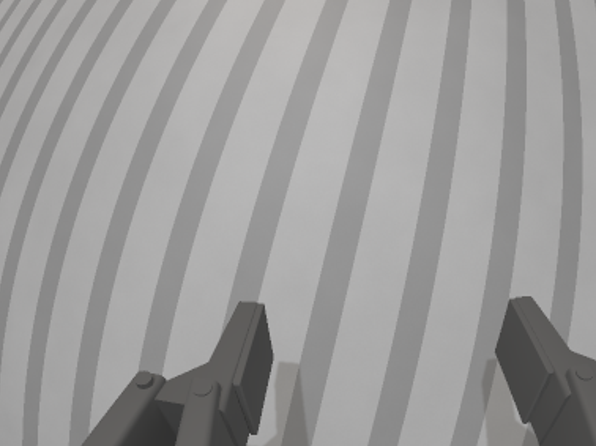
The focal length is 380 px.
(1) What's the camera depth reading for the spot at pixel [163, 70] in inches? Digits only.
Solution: 7
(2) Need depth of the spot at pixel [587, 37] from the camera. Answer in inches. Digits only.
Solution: 6.1
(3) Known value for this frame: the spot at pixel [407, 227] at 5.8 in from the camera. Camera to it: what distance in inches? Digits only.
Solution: 5.8
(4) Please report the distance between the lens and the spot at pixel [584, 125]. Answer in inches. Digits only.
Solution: 5.8
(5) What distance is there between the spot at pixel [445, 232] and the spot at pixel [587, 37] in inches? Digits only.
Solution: 6.1
